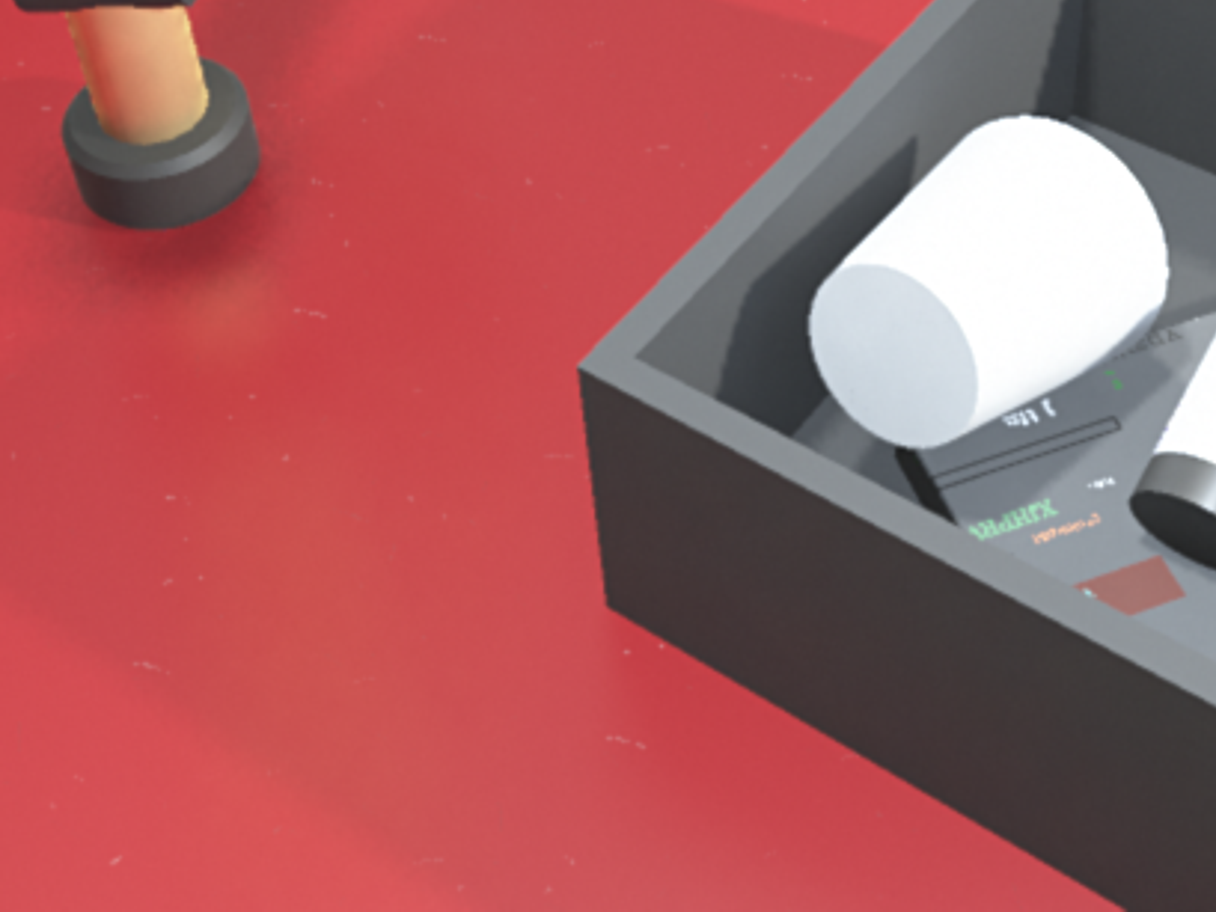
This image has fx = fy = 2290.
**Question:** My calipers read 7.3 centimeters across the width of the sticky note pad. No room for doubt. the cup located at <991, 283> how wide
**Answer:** 7.7 centimeters.

